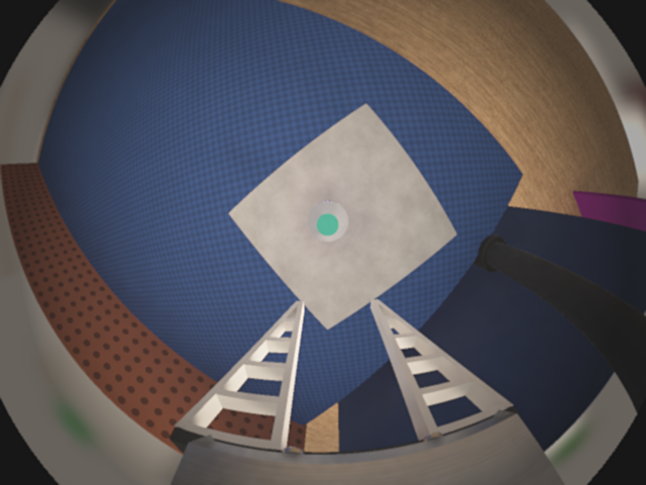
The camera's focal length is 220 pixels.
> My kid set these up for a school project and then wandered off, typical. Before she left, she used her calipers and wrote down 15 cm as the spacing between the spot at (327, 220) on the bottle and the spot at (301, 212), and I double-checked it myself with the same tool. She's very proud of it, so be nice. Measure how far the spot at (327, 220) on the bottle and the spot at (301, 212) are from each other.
15 cm
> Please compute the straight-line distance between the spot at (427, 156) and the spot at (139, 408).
89.1 cm
